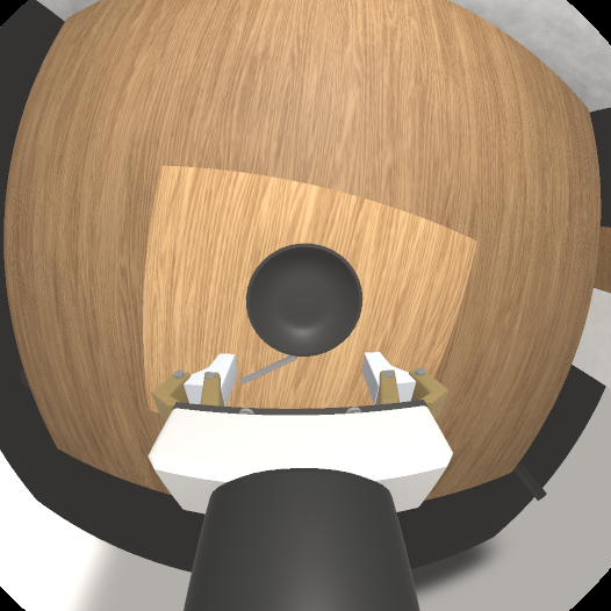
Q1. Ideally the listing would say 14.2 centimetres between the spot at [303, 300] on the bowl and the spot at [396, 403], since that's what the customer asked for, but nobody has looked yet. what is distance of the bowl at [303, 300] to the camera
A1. about 22.9 centimetres

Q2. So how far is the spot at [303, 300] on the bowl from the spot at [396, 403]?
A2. about 15.7 centimetres

